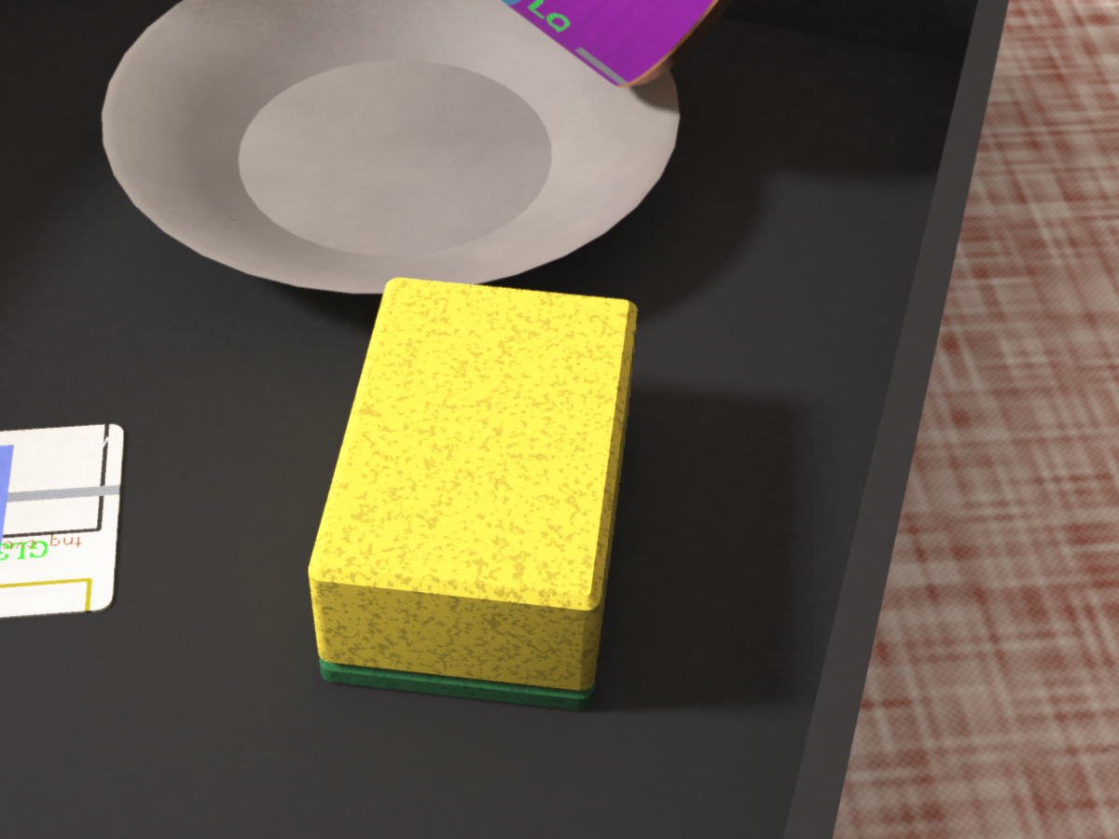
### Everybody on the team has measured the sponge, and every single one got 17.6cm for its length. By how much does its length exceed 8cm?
Going by the figure you gave, it's 9.6cm.

